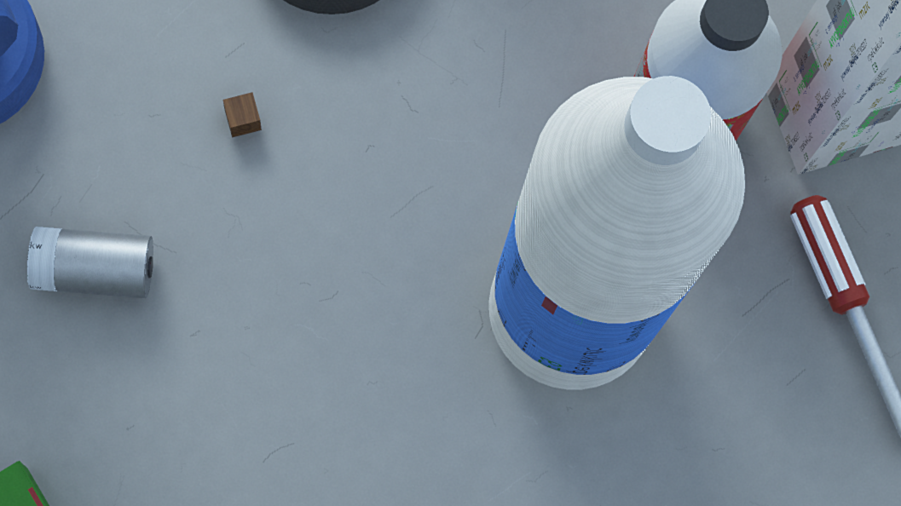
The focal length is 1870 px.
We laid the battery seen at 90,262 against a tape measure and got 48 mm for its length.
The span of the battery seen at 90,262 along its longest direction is 48 mm.
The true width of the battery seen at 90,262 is 25 mm.
